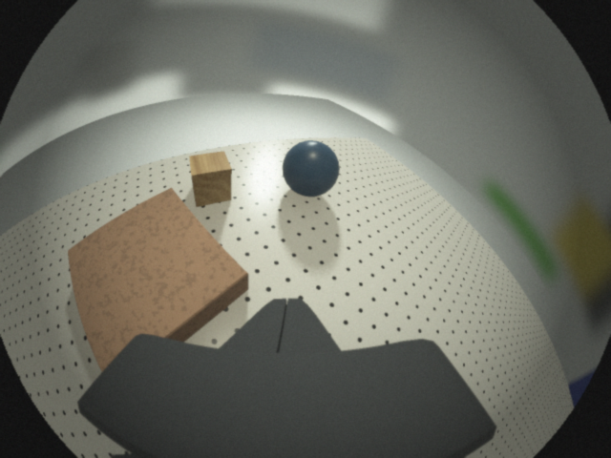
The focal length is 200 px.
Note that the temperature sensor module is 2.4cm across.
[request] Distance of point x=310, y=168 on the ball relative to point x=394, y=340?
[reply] 15.3cm
